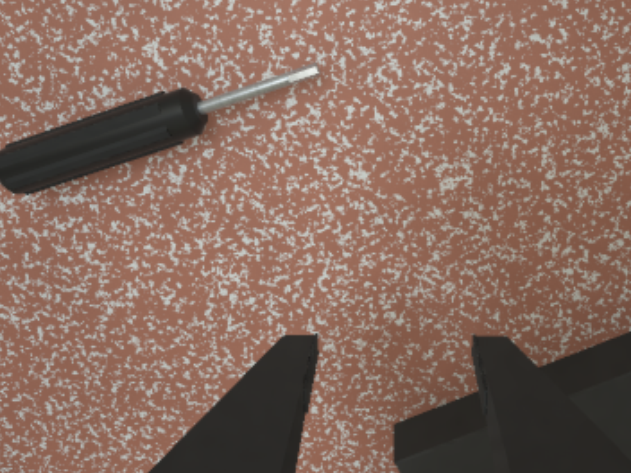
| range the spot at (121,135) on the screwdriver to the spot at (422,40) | 10.4 cm. |
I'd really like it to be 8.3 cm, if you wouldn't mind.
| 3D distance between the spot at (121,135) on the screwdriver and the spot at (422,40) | 10.4 cm. |
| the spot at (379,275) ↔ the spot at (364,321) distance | 2.1 cm. |
